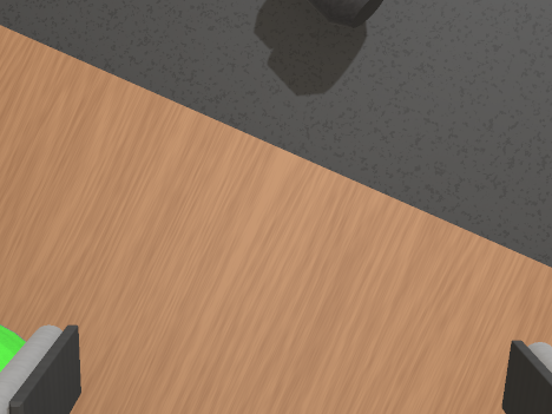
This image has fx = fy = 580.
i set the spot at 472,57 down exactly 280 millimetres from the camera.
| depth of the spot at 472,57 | 280 millimetres |
